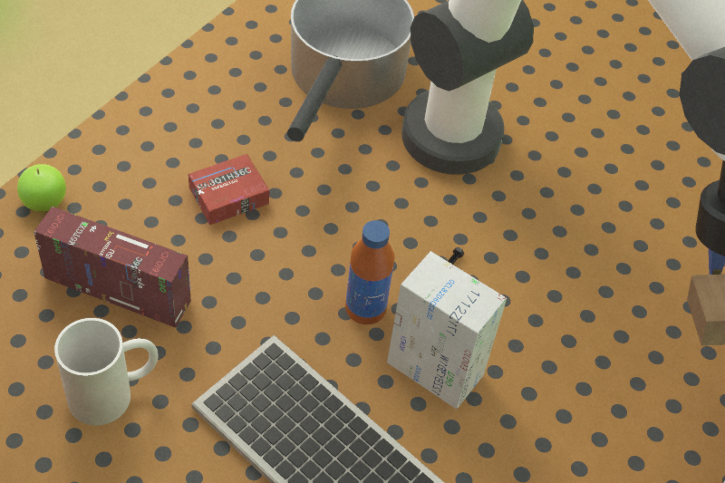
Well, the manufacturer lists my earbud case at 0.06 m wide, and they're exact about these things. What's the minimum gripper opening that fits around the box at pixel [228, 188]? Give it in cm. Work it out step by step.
Depth ≈ 147.6 cm
Edges: (196, 200), (261, 177)
Apparent span = sqrt((261 - 196)^2 + (200 - 177)^2) = 69 px
Focal length ≈ 1160 px
Actual span = depth * apparent span / focal length = 147.6 * 69 / 1160 = 8.8 cm
